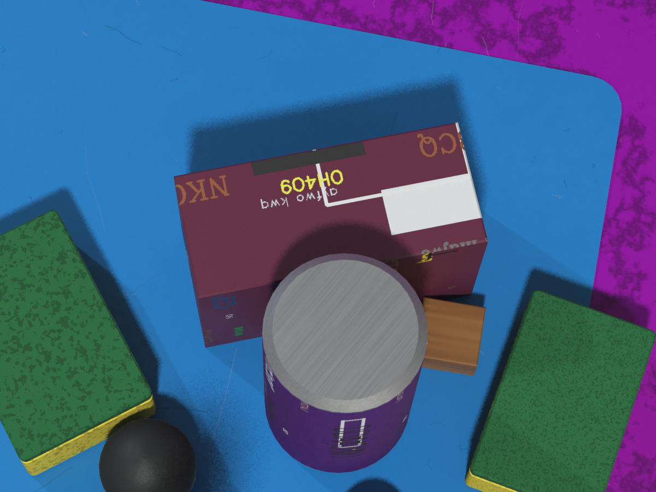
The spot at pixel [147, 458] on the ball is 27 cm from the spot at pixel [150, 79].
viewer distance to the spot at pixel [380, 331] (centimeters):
100
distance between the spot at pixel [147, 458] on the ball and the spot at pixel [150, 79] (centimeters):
27
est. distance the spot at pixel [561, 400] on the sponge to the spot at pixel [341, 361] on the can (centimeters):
18.2
